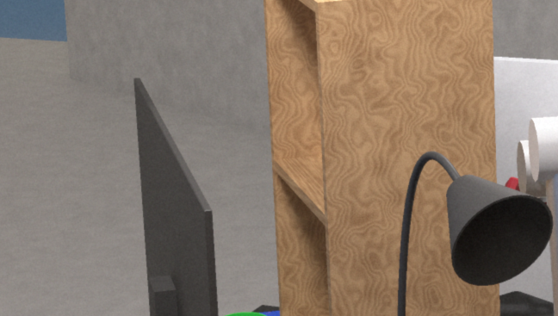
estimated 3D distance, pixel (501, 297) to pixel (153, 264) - 2.4 feet
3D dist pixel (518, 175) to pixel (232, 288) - 8.7 feet
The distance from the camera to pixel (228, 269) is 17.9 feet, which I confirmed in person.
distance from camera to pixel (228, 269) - 17.9 feet
